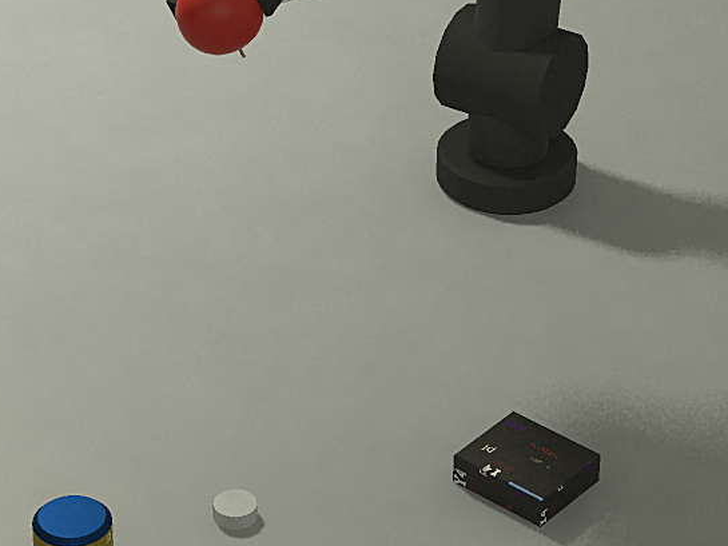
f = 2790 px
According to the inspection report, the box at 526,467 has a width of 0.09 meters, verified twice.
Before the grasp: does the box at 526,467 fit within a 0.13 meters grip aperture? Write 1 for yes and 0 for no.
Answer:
1
